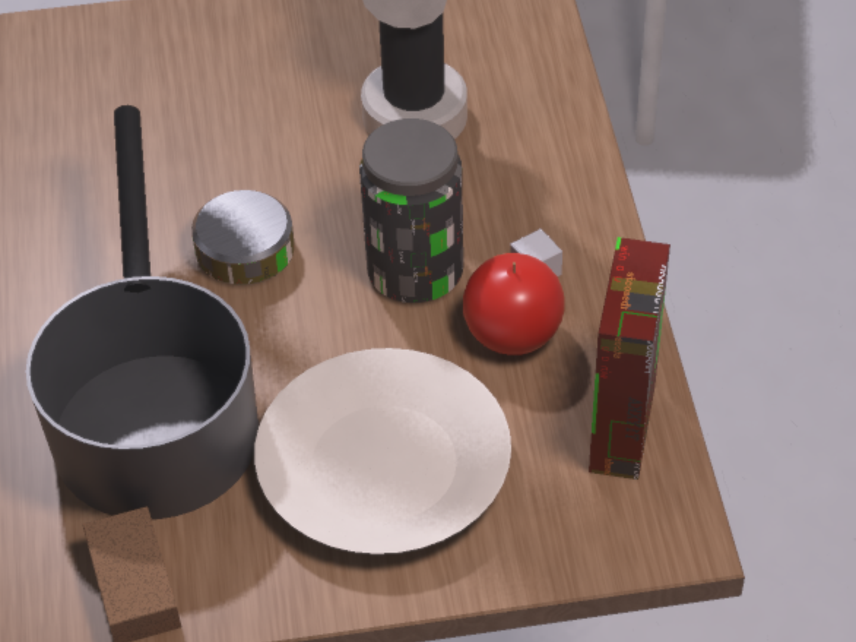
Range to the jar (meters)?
1.54
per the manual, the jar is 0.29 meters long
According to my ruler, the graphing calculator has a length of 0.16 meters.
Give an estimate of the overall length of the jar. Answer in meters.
0.29
